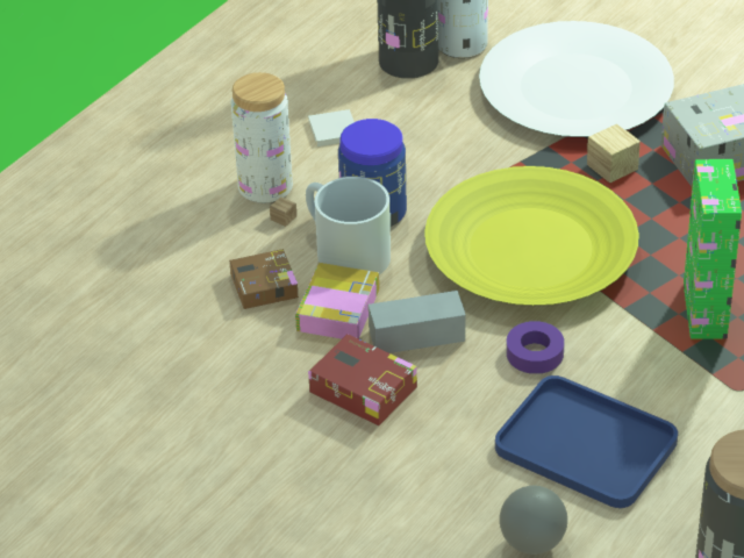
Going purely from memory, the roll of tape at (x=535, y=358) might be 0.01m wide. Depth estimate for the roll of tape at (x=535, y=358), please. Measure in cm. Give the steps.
Actual size ~ 6.1 cm
Endpoints: (506, 347), (563, 347)
Size in the image = 563 - 506 = 57 px
Focal length ~ 2140 px
Distance = focal length * actual size / size in the image = 2140 * 6.1 / 57 = 229.0 cm
